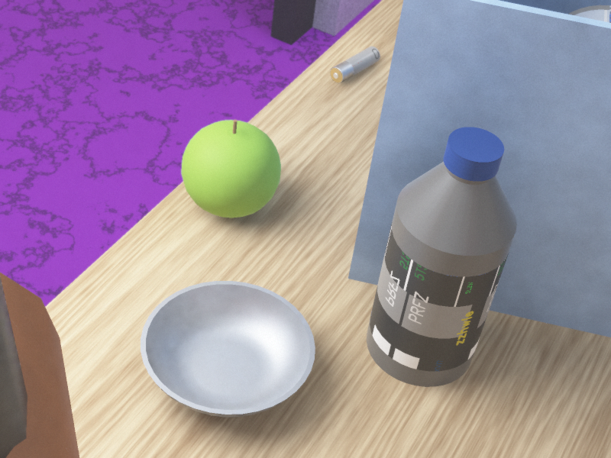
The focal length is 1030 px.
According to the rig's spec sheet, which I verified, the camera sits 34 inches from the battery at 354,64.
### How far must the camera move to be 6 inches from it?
That would be 28 inches.

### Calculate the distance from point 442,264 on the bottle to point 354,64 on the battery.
From point 442,264 on the bottle to point 354,64 on the battery it is 13 inches.

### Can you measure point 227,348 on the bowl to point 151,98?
A straight line from point 227,348 on the bowl to point 151,98 would be 67 inches long.

